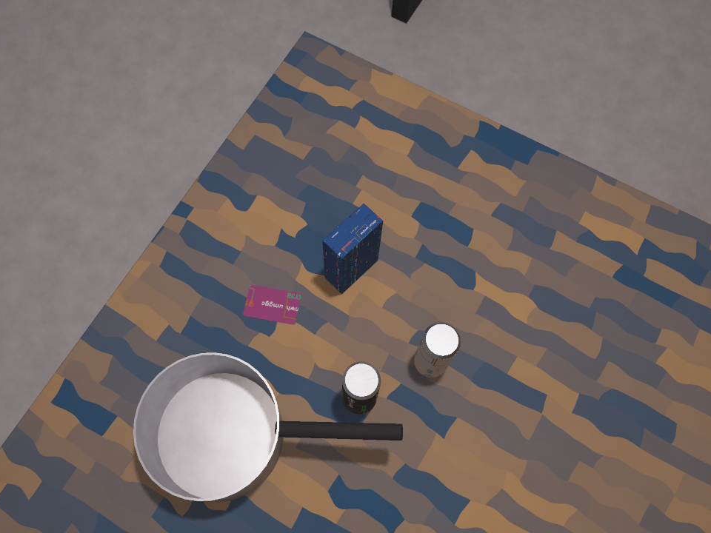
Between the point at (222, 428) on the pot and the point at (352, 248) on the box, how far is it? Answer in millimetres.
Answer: 342
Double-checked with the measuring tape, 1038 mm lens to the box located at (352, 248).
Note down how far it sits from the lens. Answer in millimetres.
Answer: 1038
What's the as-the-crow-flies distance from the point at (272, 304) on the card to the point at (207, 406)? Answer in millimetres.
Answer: 196
